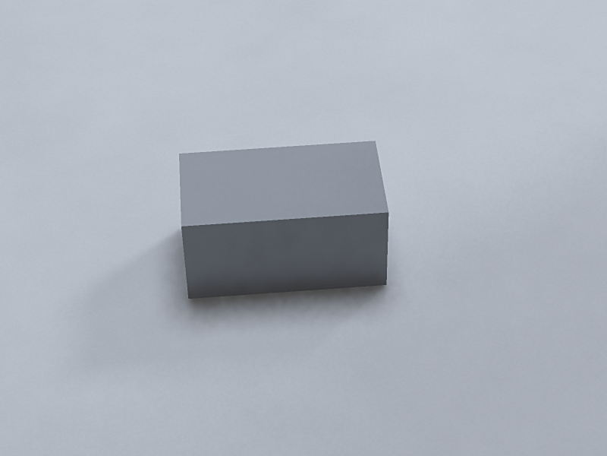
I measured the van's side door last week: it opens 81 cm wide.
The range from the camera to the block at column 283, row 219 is 41.8 cm.
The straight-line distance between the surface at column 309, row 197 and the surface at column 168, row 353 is 6.1 cm.
